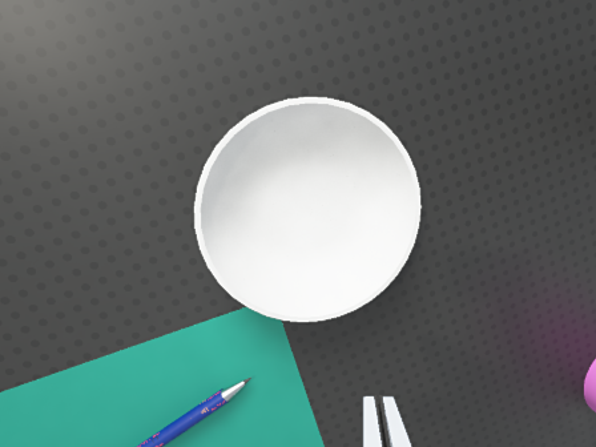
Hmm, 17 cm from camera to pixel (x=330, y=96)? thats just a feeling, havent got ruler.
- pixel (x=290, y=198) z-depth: 23.1 cm
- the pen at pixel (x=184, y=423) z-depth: 25 cm
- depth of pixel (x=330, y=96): 22.4 cm
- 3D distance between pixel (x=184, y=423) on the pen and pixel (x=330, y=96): 23 cm
